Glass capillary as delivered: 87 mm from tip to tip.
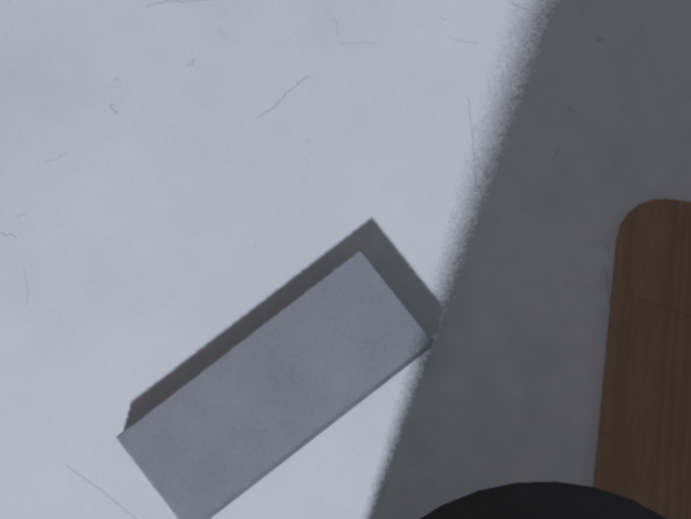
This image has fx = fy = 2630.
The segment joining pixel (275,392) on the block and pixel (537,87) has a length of 120 mm.
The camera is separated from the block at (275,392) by 736 mm.
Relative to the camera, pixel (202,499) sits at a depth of 731 mm.
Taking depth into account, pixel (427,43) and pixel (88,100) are 101 mm apart.
